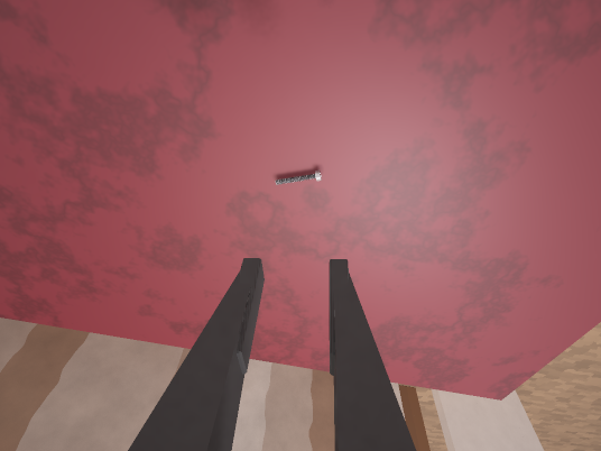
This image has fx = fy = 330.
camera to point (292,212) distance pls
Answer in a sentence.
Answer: Point (292,212) is at a depth of 26 cm.
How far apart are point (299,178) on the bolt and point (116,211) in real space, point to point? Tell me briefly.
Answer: Straight-line distance, point (299,178) on the bolt to point (116,211): 14.7 cm.
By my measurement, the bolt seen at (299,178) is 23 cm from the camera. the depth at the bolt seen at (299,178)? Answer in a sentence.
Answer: In camera coordinates, the bolt seen at (299,178) has a depth of 23 cm.
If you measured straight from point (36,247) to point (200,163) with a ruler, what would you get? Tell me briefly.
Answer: Straight-line distance, point (36,247) to point (200,163): 16.8 cm.
